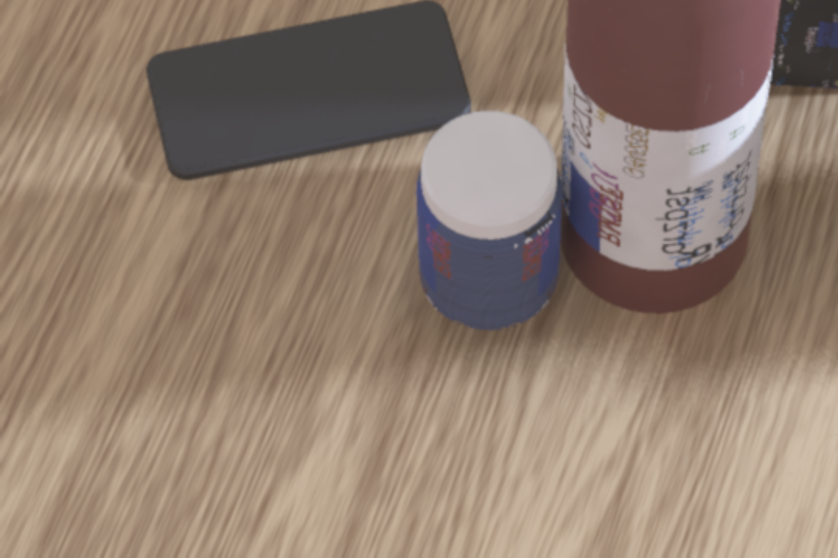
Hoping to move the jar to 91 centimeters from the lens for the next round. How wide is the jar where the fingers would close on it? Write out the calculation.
Depth ≈ 145.2 cm
Endpoints: (417, 219), (560, 219)
Size in pixels = 560 − 417 = 143 px
Focal length ≈ 3310 px
Physical size = depth × size in pixels / focal length = 145.2 × 143 / 3310 = 6.3 cm
